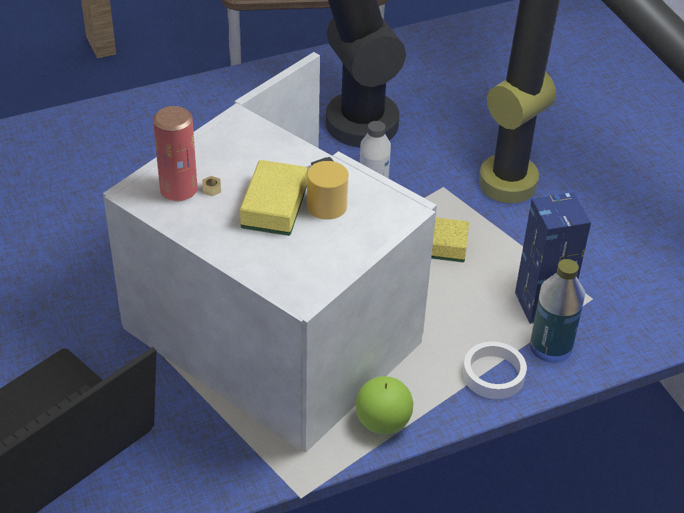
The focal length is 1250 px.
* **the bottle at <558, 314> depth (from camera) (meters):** 1.9
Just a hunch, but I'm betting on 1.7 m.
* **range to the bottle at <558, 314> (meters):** 1.9
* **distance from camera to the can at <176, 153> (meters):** 1.7
